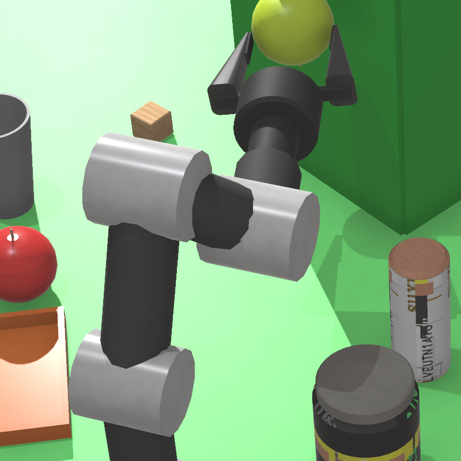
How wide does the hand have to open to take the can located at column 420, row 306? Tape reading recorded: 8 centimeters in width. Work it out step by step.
Physical span = 8.0 cm (given)
There's nothing to calculate: the width is 8.0 cm.
